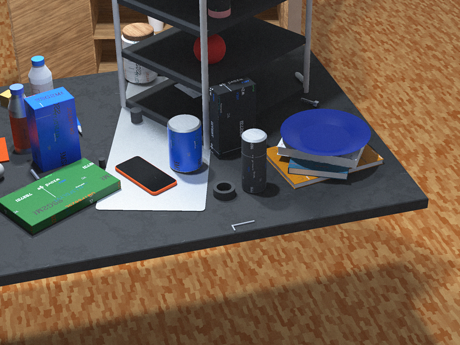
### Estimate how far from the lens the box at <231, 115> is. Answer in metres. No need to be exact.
2

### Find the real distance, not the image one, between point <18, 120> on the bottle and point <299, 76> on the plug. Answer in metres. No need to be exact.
0.7

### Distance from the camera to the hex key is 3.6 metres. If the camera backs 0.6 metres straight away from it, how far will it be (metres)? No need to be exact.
4.2

